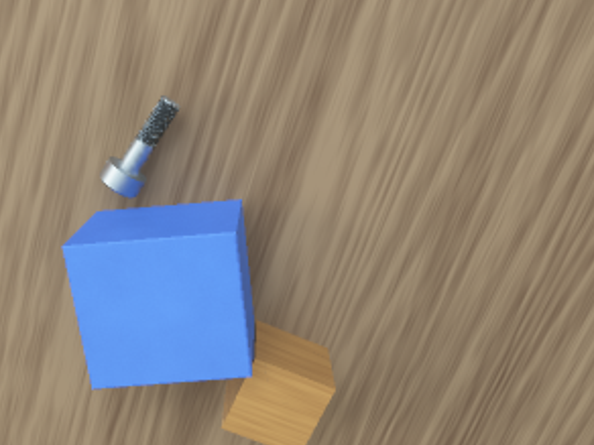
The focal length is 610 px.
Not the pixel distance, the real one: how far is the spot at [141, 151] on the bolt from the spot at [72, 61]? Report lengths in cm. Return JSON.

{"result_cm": 4}

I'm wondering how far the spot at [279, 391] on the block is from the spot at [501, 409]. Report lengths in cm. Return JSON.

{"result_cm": 10.6}

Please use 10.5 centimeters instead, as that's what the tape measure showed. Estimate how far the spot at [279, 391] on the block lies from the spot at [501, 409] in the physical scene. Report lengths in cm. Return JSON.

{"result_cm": 10.5}

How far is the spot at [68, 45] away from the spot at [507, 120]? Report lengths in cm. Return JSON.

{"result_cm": 15.7}

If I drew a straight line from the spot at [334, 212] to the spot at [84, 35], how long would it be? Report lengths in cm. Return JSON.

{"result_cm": 10.8}

